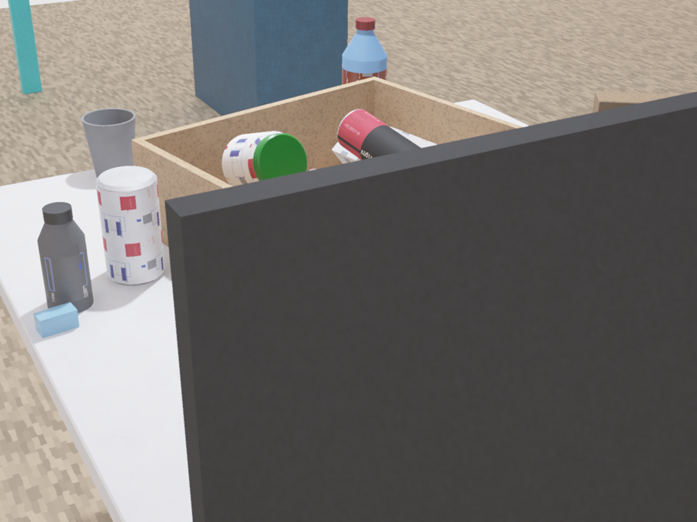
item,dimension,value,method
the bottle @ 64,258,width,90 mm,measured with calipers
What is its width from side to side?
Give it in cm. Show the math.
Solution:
Physical size ≈ 9.0 cm (as stated)
No estimate is needed, so the answer is 9.0 cm.
